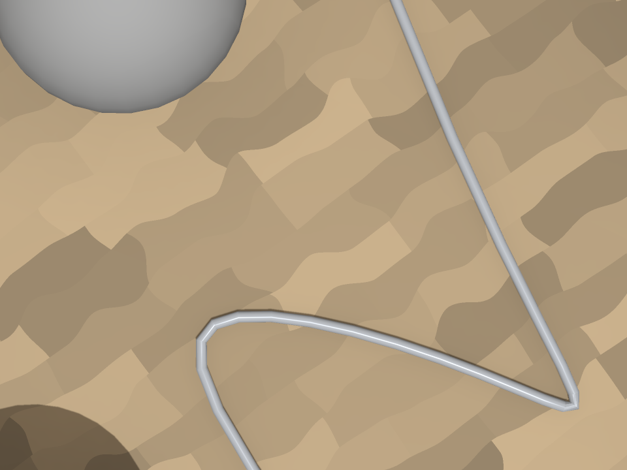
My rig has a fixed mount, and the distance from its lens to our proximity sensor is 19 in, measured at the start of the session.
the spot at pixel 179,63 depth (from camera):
14.3 in
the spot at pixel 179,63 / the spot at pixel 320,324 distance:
3.4 in
